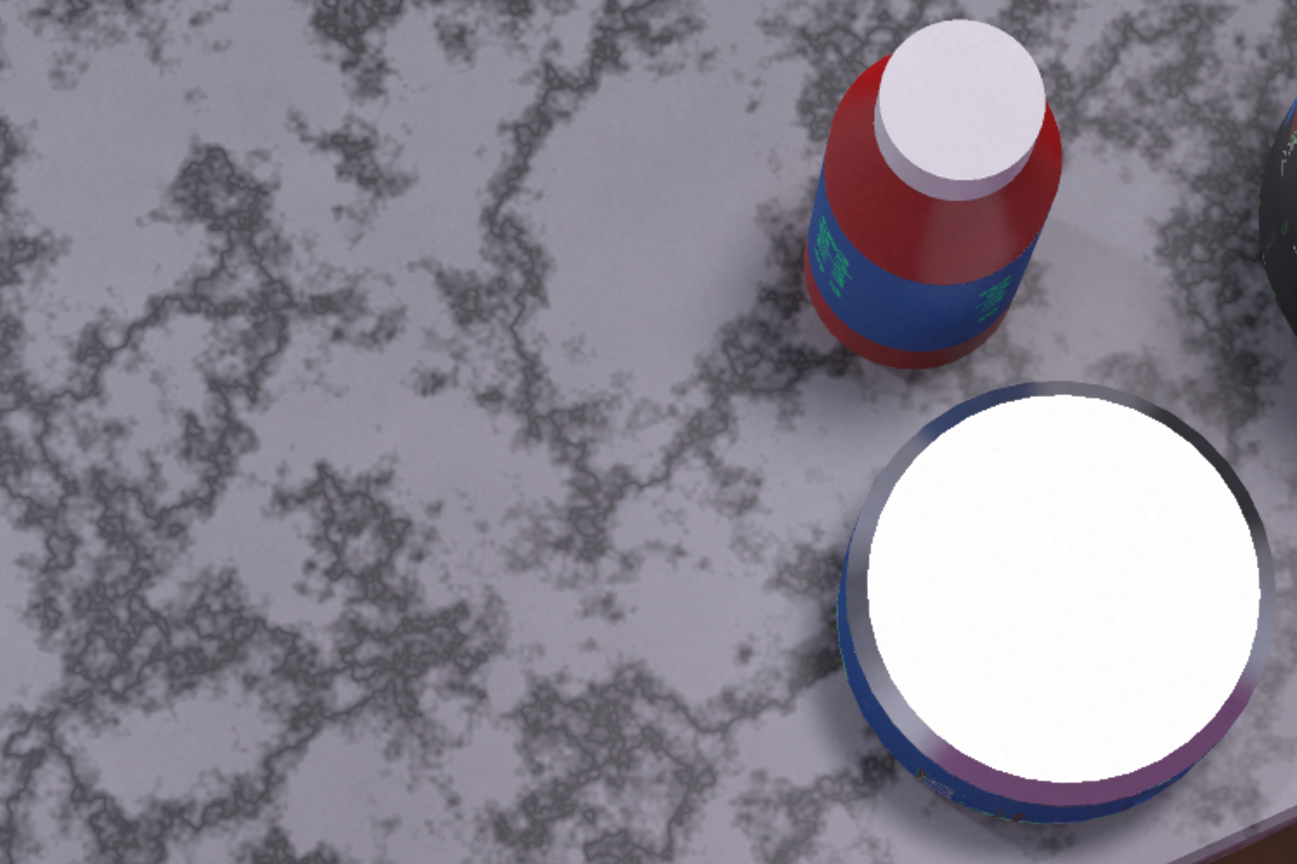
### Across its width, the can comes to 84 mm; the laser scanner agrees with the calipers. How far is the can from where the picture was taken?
814 mm

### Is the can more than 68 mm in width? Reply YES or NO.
YES

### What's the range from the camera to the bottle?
761 mm

